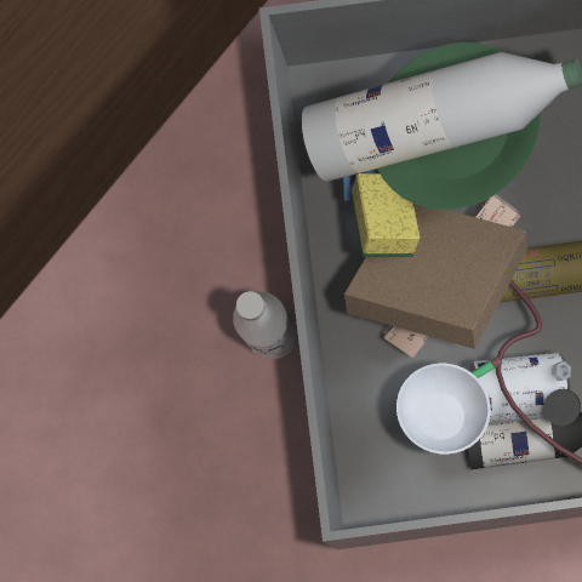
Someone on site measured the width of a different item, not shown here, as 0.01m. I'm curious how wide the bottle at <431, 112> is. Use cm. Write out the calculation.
Distance ≈ 232.8 cm
Opposite edges: (433, 71), (454, 147)
Size in the image = √((454 - 433)² + (147 - 71)²) = 79 px
Focal length ≈ 2120 px
Real size = distance · size in the image / focal length = 232.8 · 79 / 2120 = 8.7 cm
